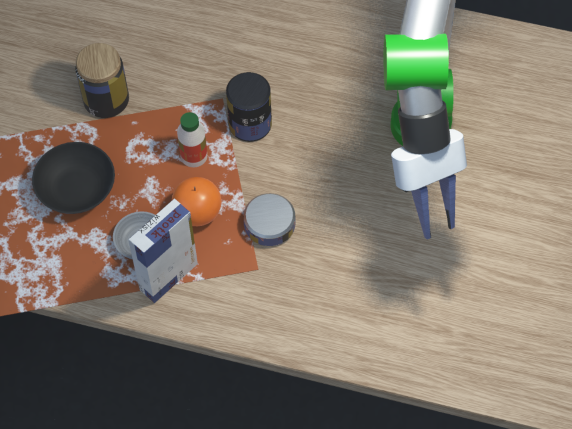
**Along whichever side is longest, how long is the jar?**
Around 0.14 metres.

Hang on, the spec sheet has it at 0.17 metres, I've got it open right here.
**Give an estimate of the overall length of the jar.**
0.17 metres.

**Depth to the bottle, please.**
Around 3.03 metres.

